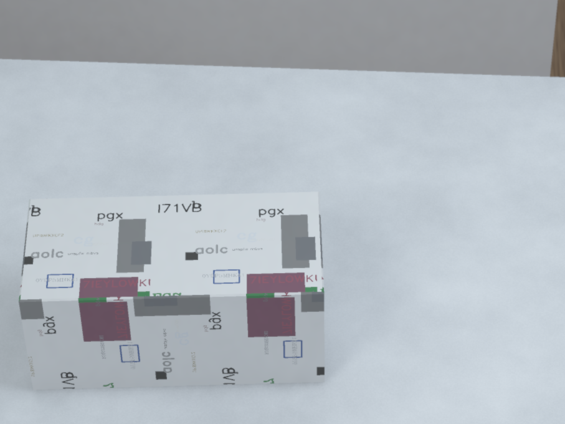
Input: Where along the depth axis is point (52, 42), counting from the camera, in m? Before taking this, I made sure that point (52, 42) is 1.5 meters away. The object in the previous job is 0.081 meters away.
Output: The depth is 1.5 metres.
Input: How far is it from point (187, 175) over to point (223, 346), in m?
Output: 0.152 metres
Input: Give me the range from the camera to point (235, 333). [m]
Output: That's 0.934 metres.
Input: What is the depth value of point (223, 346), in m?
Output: 0.941 metres.
